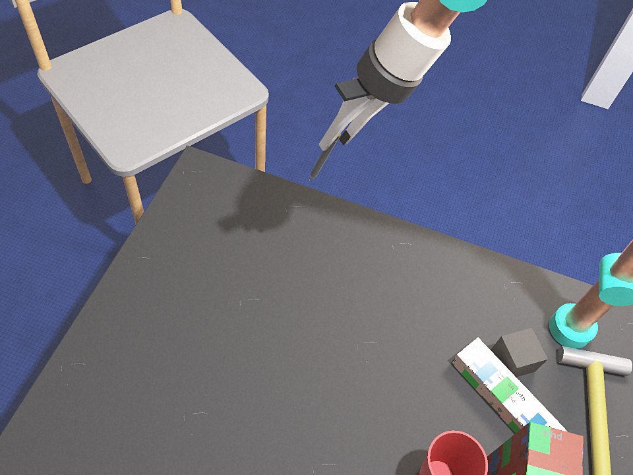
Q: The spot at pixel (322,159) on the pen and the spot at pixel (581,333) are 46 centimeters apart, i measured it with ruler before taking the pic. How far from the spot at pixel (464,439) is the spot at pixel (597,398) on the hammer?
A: 23.5 centimeters
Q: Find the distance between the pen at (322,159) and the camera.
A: 76.5 centimeters
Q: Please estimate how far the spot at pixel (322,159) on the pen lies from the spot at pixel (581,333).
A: 46 centimeters
